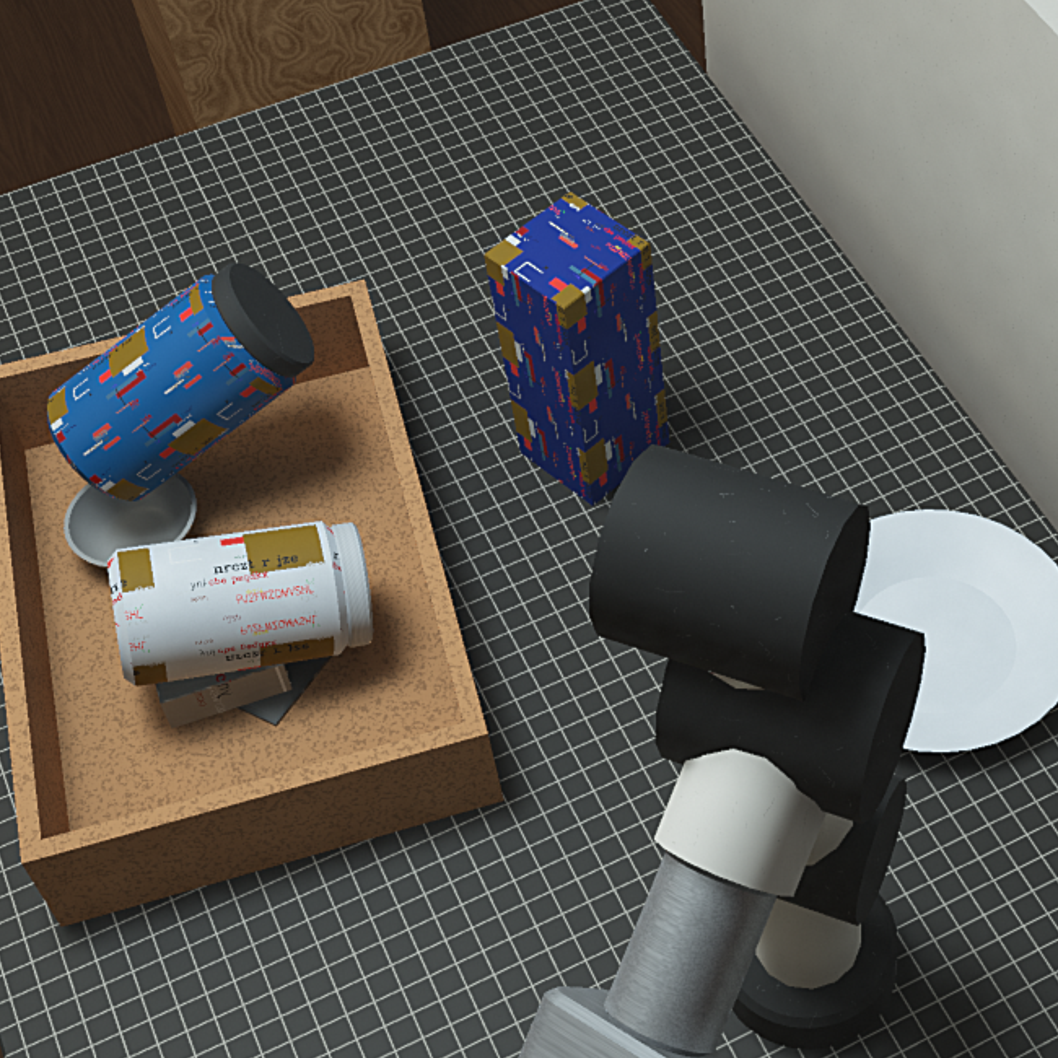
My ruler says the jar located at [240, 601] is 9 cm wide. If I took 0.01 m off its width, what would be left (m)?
0.08

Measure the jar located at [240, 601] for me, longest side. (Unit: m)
0.16

